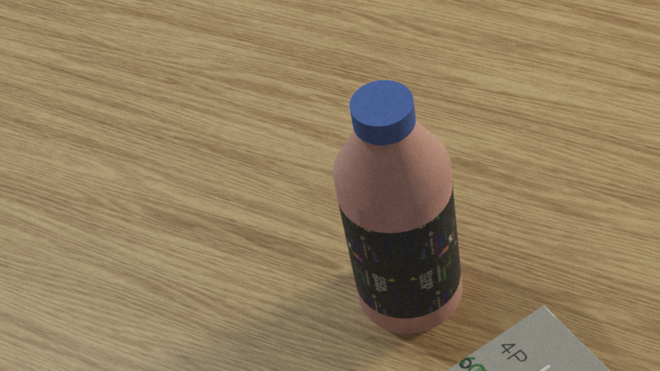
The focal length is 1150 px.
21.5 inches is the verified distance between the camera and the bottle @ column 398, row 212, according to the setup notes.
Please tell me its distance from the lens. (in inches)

21.5

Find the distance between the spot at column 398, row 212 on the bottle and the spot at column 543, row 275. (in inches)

5.2

